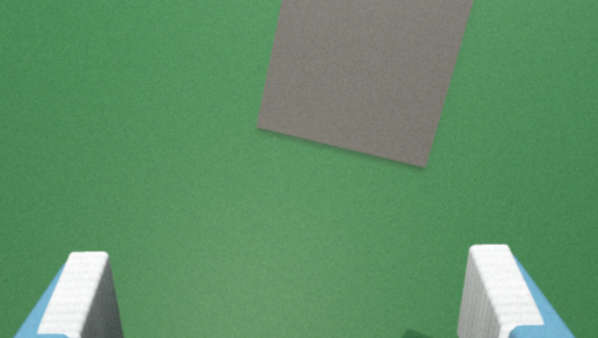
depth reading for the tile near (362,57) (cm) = 35.8
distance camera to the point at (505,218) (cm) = 38.1
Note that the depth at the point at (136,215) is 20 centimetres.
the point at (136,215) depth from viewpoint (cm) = 20
